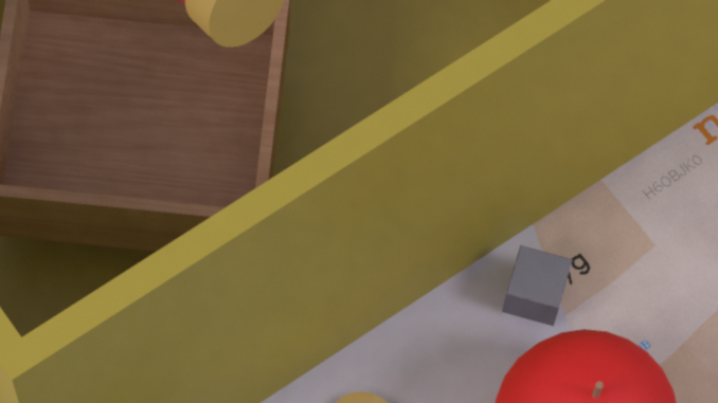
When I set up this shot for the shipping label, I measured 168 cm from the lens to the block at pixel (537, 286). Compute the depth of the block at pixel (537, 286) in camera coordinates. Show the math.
Distance = 168.0 cm (from the question)
So the depth is 168.0 cm.
